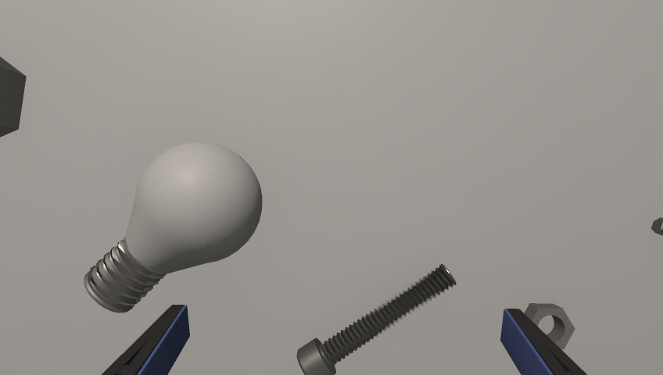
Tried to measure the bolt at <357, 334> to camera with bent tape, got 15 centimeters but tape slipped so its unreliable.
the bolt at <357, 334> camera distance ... 13 centimeters
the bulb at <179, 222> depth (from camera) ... 10.8 centimeters
